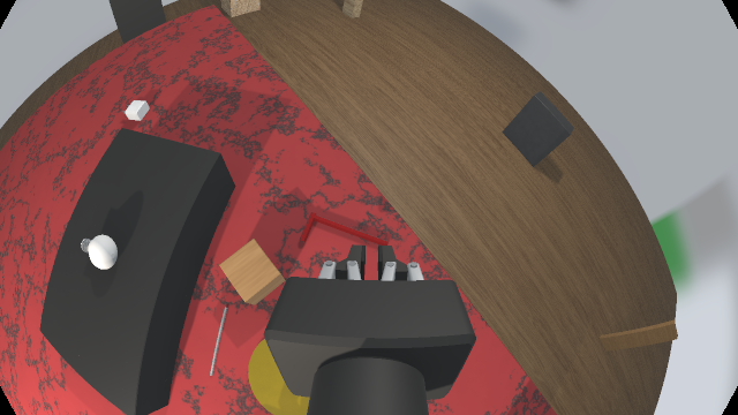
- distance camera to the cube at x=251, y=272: 7 inches.
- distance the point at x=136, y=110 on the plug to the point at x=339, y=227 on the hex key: 13 inches.
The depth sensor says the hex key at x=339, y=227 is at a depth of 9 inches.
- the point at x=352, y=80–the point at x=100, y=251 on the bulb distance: 71 inches.
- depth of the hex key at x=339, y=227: 9 inches.
